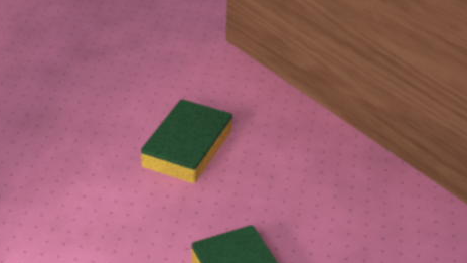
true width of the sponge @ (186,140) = 7 cm
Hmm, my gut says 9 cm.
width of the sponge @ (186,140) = 7 cm
